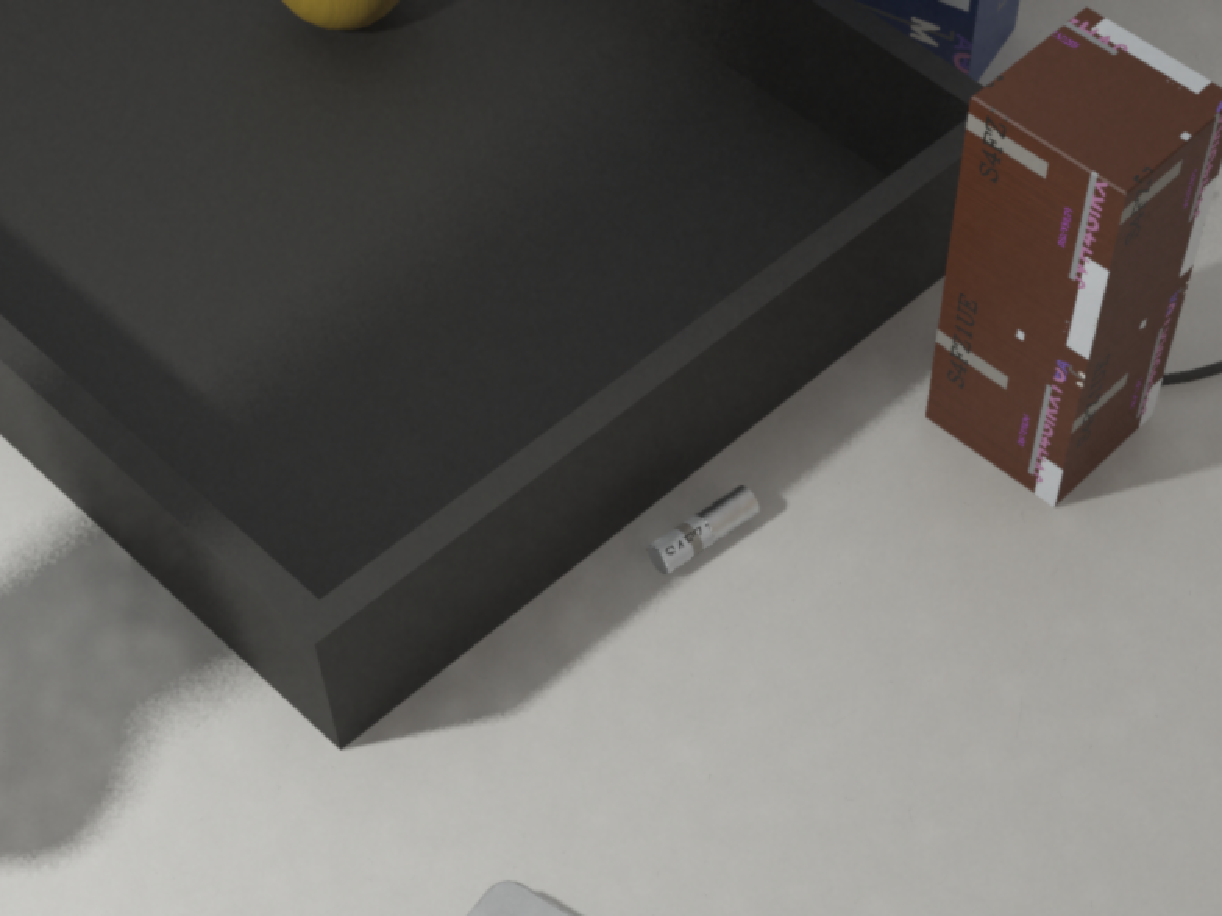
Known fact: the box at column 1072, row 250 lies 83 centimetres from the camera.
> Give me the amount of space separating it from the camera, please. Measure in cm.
The z-distance from the camera to the box at column 1072, row 250 is 83 centimetres.
